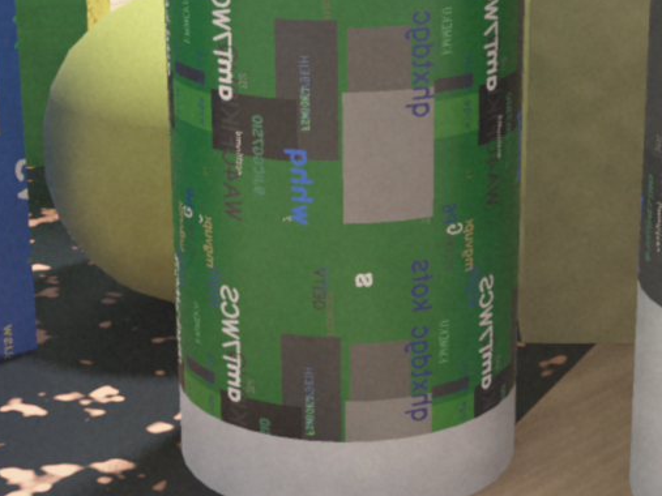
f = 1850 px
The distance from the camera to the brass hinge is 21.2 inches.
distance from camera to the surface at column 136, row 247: 15.8 inches.
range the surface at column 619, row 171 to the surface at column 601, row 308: 1.2 inches.
